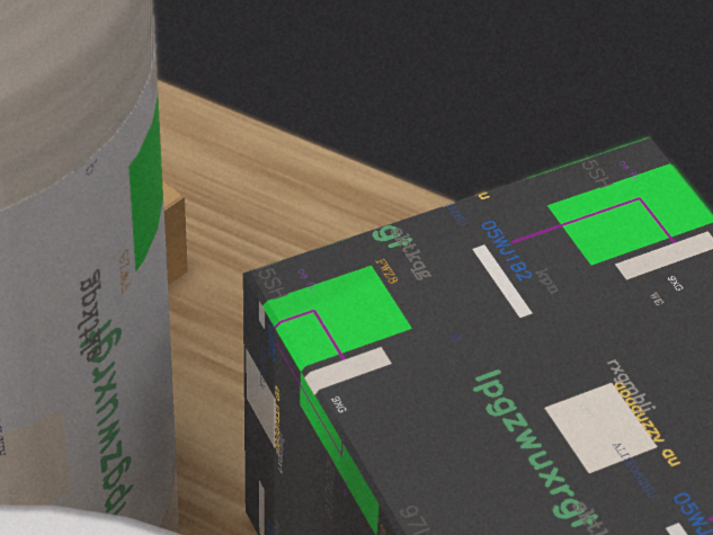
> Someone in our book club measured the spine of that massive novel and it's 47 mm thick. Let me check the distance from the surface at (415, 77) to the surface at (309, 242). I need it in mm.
953
